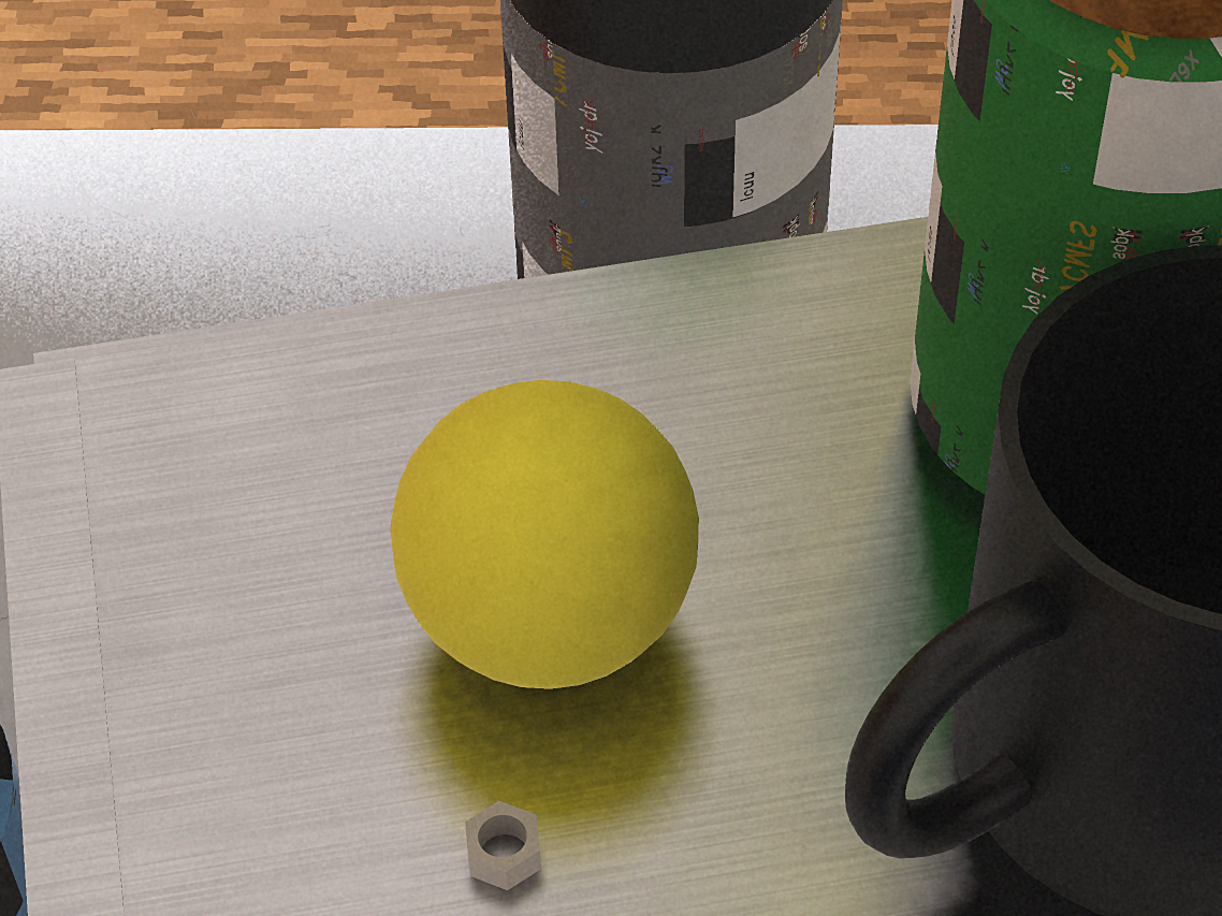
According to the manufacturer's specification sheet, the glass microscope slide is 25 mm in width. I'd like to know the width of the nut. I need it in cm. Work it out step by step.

Distance ≈ 47.8 cm
Endpoints: (467, 848), (538, 842)
Size in the image = √((538 − 467)² + (848 − 842)²) = 71 px
Focal length ≈ 2680 px
Real size = distance × size in the image ÷ focal length = 47.8 × 71 ÷ 2680 = 1.3 cm
